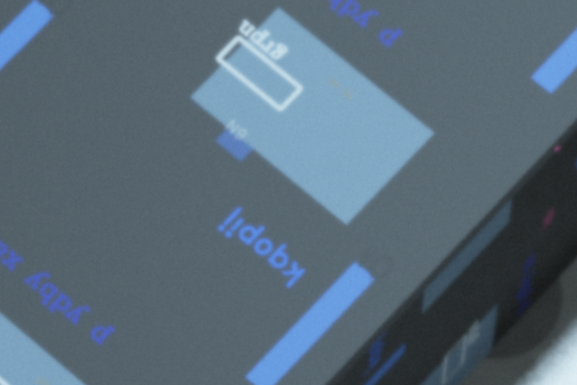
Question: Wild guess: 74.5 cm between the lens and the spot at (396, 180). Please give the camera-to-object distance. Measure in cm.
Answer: About 61.1 cm

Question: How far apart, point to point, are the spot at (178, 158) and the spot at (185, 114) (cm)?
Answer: About 0.6 cm

